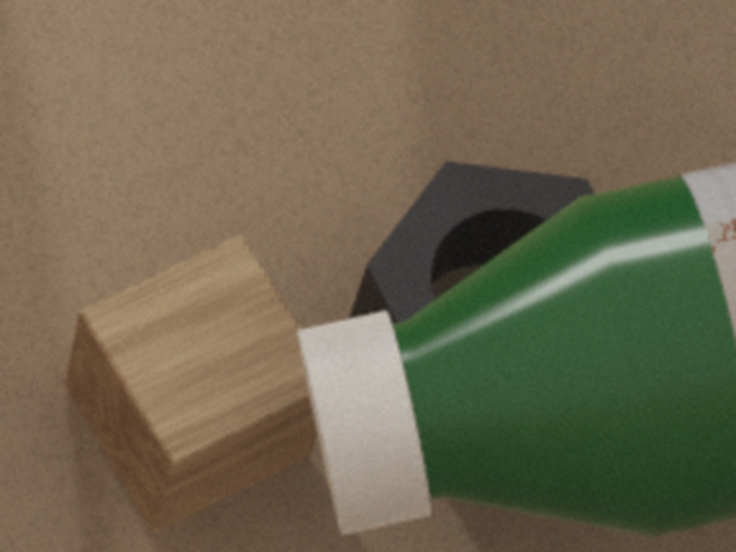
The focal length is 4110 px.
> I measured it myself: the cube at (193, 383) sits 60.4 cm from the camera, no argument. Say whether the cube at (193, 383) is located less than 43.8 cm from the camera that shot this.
No
